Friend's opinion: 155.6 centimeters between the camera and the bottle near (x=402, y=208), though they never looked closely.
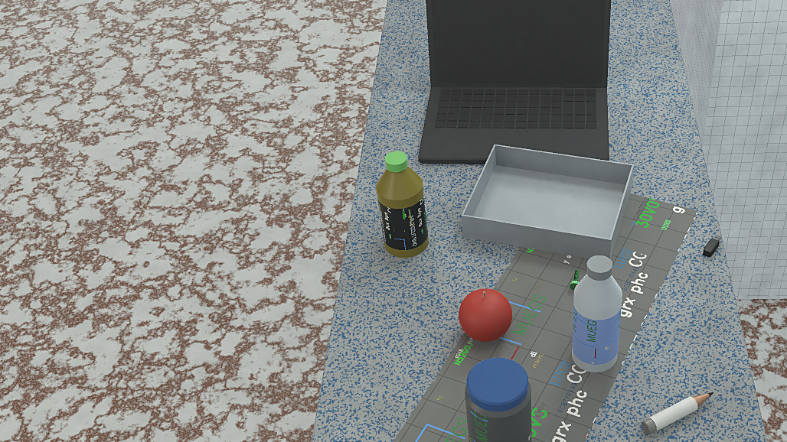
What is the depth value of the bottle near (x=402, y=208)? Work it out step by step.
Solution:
True size: about 6.2 cm
Opposite edges: (379, 207), (424, 201)
Size in pixels = sqrt((424 - 379)^2 + (207 - 201)^2) = 45 px
Focal length: about 1010 px
Depth = focal length * true size / size in pixels = 1010 * 6.2 / 45 = 139.2 cm
